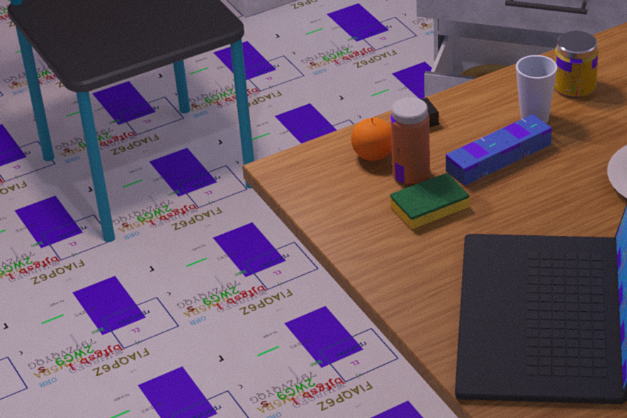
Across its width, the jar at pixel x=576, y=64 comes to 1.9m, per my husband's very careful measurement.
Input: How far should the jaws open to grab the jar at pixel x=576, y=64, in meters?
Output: Roughly 0.07m. The 1.9m figure must have the wrong number or unit.
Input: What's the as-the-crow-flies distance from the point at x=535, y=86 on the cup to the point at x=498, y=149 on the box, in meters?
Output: Close to 0.13m.
